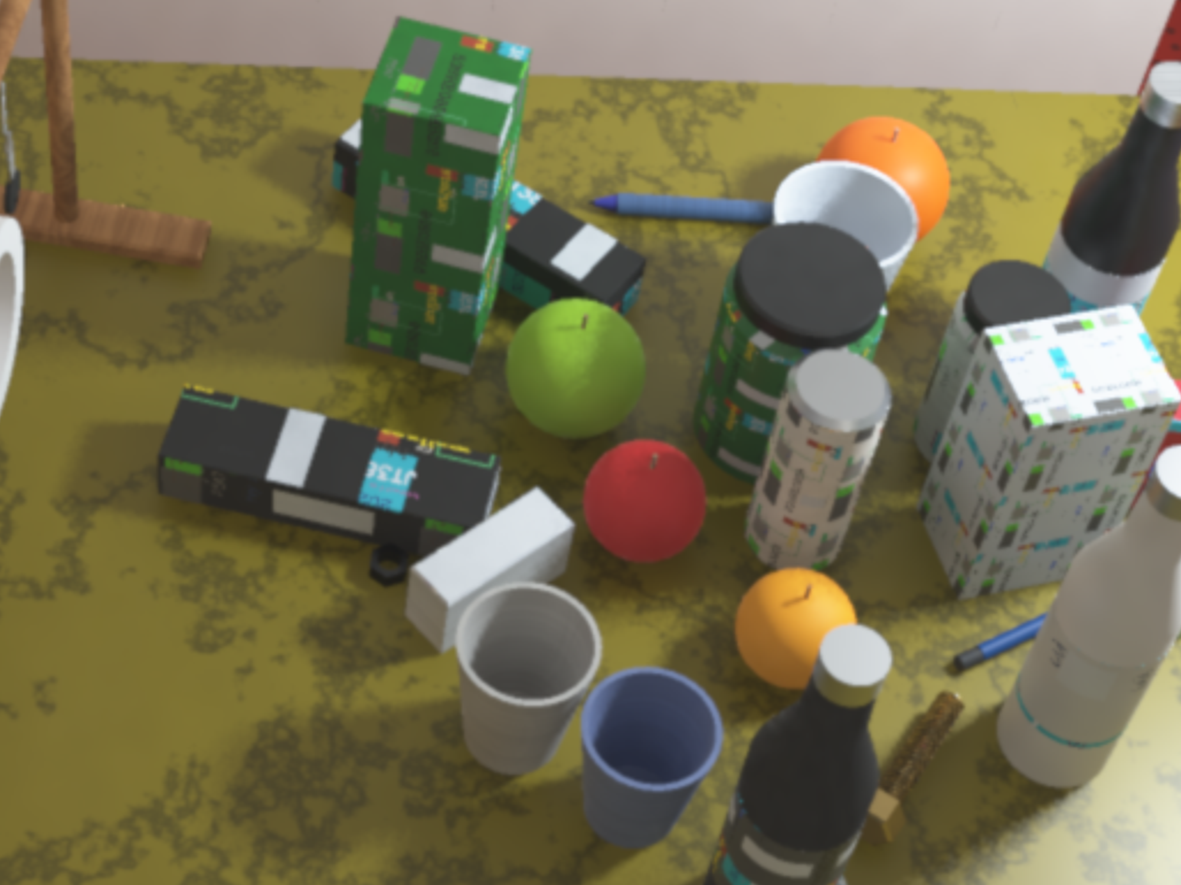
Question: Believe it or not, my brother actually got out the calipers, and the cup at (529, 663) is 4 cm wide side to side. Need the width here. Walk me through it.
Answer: Actual size ≈ 4.0 cm (as stated)
There's nothing to calculate: the width is 4.0 cm.
